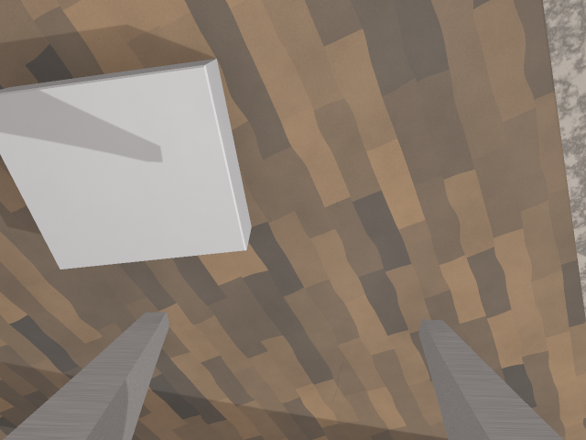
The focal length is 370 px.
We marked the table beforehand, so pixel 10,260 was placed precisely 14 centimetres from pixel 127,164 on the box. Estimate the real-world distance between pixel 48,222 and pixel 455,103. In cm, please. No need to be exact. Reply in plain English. It comes to 24 centimetres.
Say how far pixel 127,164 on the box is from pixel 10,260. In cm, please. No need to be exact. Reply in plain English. 14 centimetres, as you mentioned.
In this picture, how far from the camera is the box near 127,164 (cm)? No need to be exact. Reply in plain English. It's 19 centimetres away.
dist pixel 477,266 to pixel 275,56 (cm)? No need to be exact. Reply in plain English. 19 centimetres
